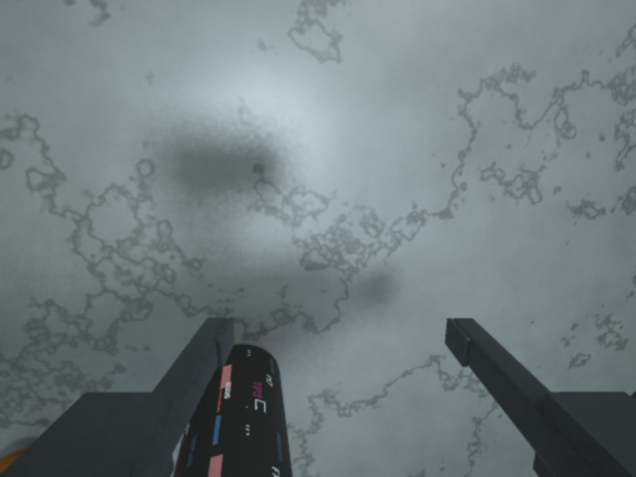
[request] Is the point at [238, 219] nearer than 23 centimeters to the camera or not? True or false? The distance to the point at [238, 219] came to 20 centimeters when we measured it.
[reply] True
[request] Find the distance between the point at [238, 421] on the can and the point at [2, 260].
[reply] Approx. 16 centimeters
